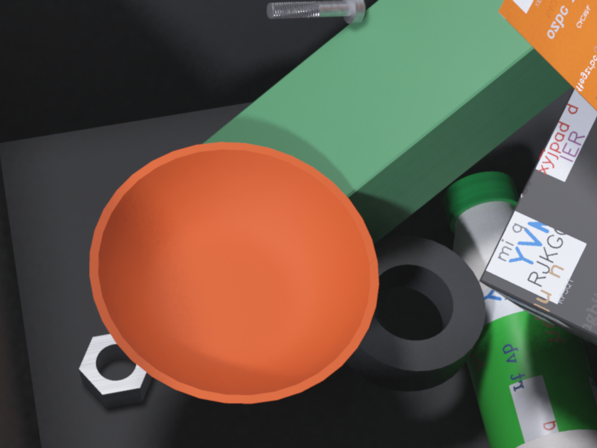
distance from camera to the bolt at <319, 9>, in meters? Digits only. 0.702
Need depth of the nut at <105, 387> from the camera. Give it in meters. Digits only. 0.754
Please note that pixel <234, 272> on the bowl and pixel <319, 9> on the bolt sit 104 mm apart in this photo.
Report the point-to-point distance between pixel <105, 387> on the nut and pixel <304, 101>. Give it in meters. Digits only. 0.144
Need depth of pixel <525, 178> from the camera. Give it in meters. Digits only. 0.837
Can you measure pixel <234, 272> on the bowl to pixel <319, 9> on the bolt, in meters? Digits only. 0.104
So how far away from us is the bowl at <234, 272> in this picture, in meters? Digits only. 0.701
